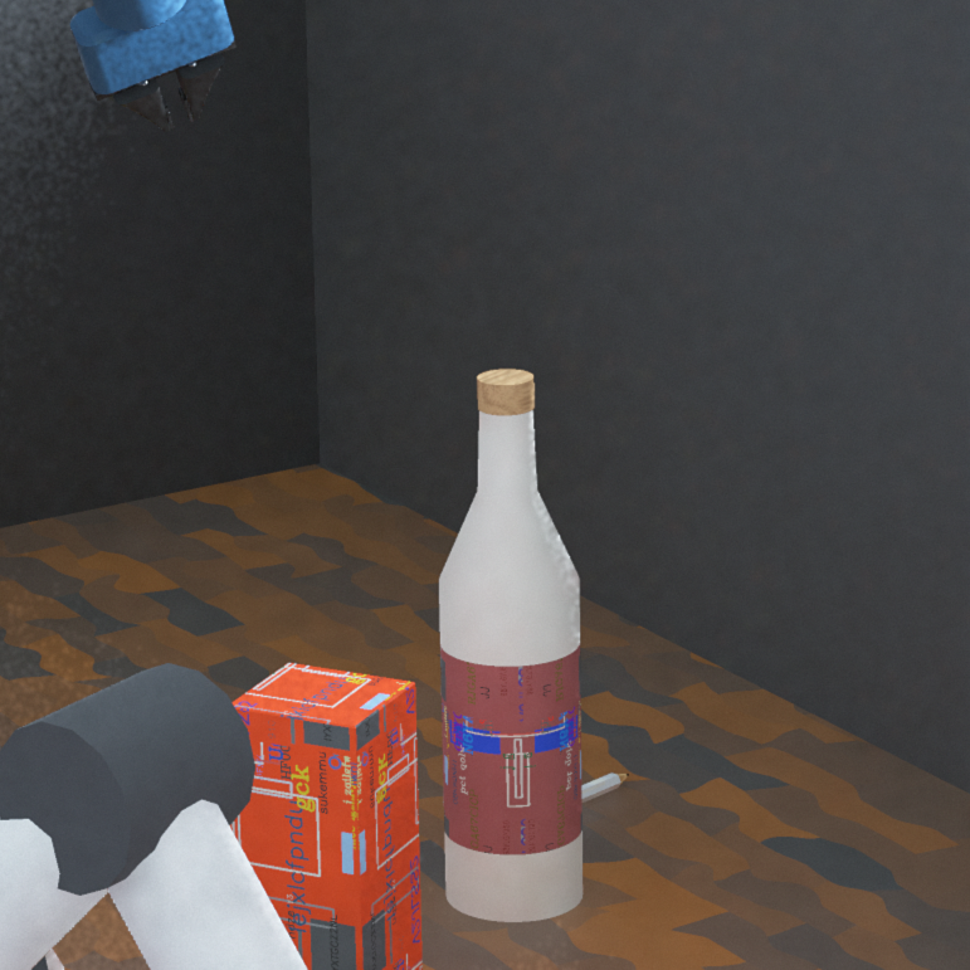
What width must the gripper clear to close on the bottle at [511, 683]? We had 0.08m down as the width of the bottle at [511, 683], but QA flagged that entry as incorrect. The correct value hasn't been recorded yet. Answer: 0.07m.
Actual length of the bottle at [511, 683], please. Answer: 0.31m.
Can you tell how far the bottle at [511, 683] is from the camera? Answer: 2.21m.
